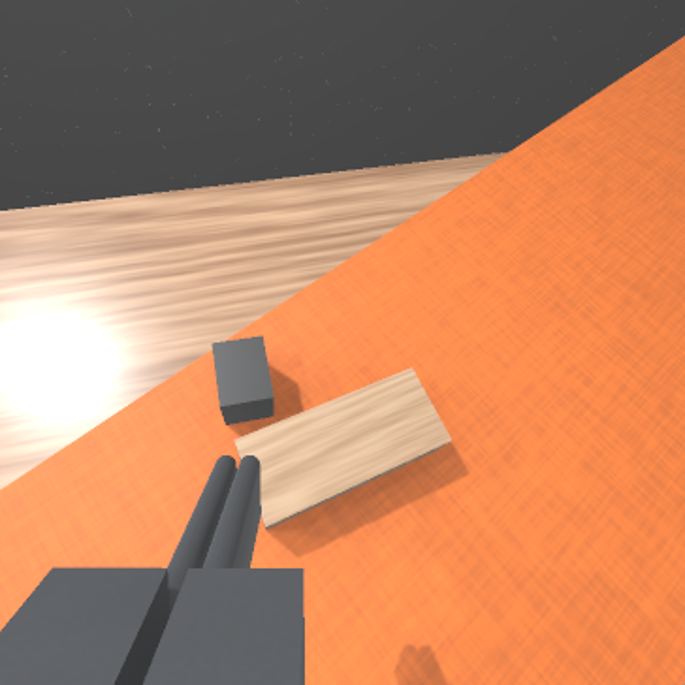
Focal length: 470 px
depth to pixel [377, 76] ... 568 mm
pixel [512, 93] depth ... 657 mm
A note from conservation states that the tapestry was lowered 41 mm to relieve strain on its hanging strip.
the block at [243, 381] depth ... 194 mm
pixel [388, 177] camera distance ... 295 mm
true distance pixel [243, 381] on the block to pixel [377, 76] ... 519 mm
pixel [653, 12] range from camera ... 598 mm
